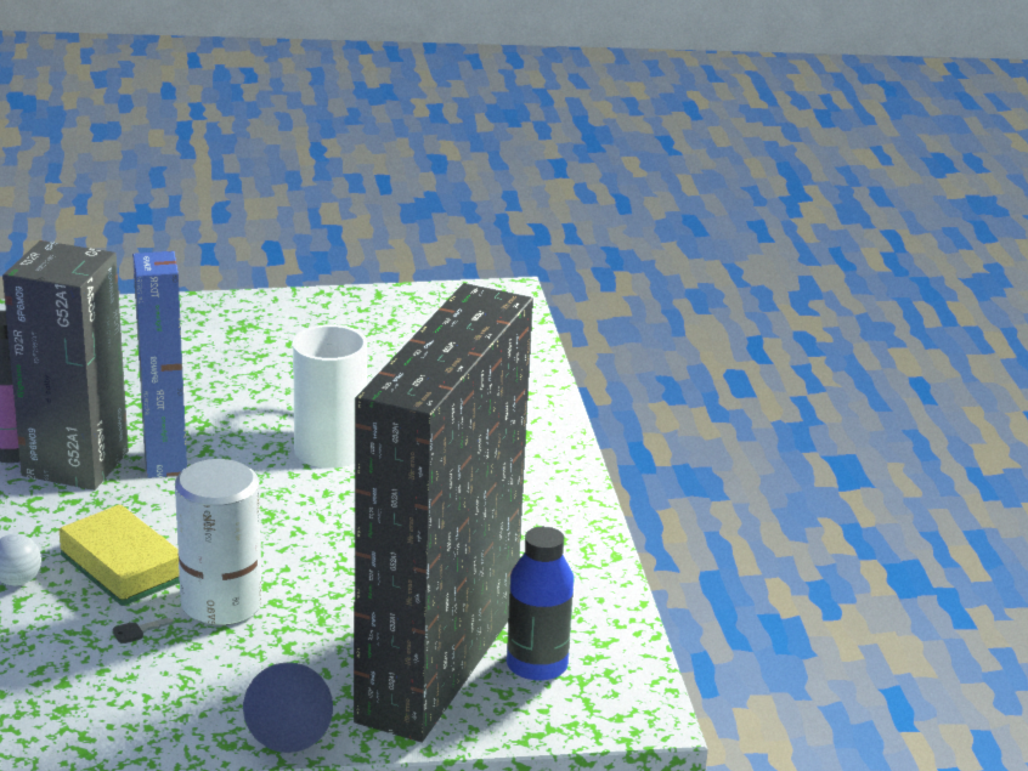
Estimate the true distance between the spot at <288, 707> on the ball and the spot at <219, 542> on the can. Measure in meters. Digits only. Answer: 0.18
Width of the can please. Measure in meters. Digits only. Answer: 0.06
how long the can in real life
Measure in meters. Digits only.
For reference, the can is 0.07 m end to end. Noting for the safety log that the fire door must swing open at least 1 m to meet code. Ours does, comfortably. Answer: 0.07
